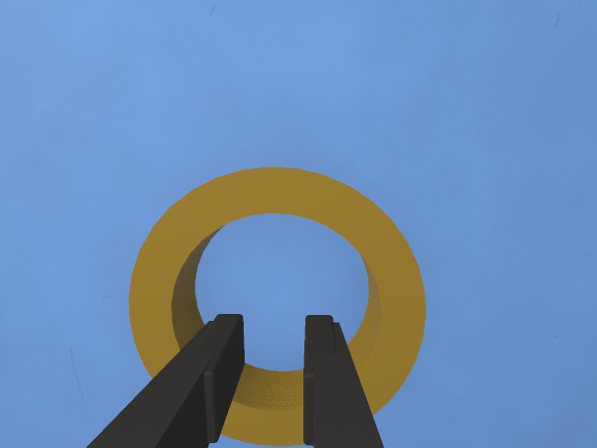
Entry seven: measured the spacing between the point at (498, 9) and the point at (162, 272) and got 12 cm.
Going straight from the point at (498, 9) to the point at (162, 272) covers 12 cm.
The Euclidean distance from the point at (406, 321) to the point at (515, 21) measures 9.1 cm.
